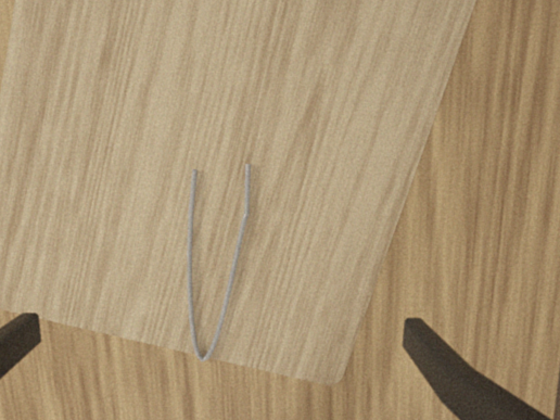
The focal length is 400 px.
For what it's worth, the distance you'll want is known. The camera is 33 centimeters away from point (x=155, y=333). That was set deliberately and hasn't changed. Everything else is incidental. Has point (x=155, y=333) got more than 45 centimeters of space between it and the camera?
No
